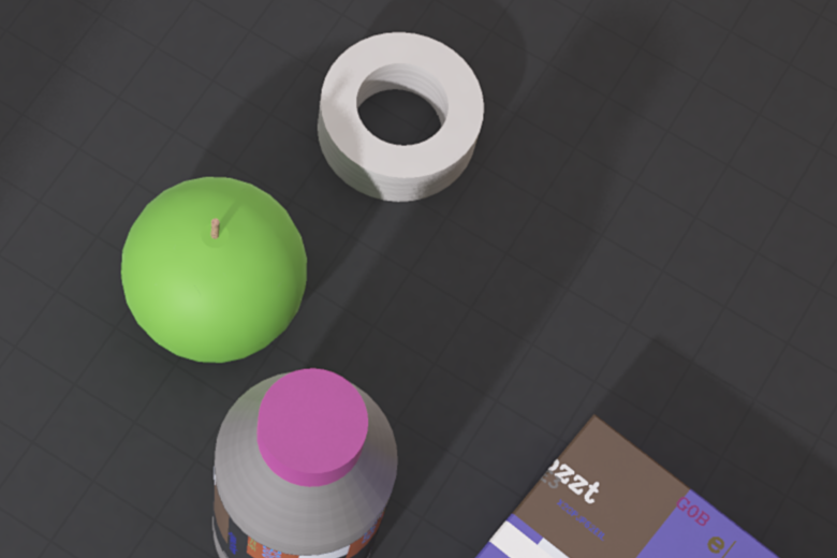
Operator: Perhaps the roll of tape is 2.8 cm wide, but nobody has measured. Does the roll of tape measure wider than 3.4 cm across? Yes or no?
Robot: yes
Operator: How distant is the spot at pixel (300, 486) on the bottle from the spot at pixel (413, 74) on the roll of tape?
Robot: about 19.9 cm
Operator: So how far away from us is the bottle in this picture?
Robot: about 52.6 cm
